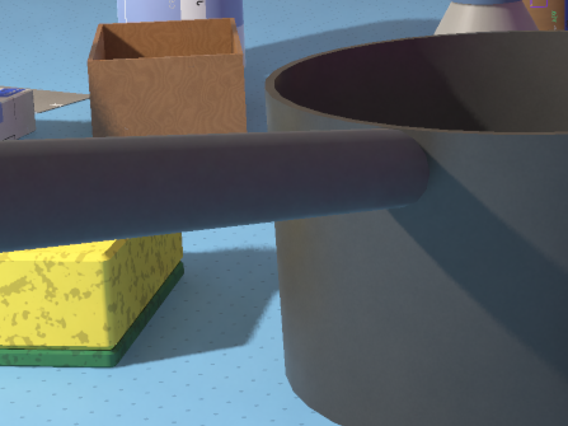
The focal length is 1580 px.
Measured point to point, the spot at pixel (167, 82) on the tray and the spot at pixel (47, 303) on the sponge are 32.8 cm apart.
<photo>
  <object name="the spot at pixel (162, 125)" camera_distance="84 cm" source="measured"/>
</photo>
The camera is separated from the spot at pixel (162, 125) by 84 cm.
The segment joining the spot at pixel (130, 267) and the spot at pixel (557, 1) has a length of 35.7 cm.
